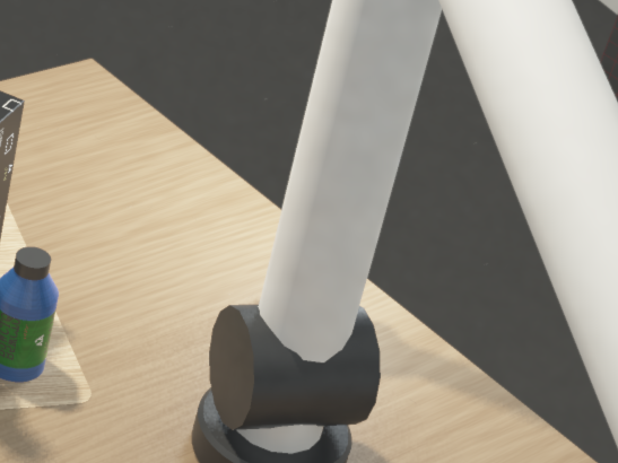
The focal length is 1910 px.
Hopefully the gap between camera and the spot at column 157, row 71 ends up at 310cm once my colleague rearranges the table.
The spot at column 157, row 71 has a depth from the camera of 390.6cm.
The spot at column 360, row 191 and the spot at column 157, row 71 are 250.3cm apart.
